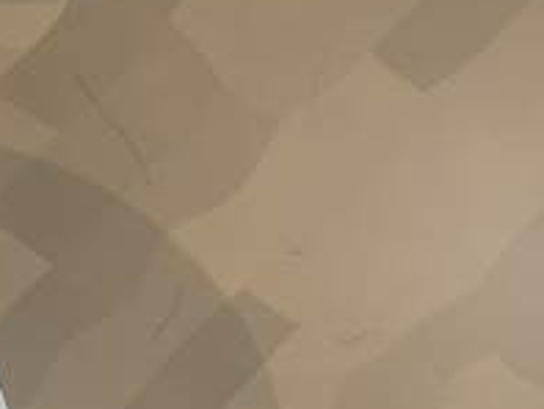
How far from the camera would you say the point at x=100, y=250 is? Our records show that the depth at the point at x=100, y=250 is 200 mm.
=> 200 mm
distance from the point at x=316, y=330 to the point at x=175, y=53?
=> 55 mm
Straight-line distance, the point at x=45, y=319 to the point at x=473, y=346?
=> 75 mm
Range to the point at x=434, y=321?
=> 211 mm
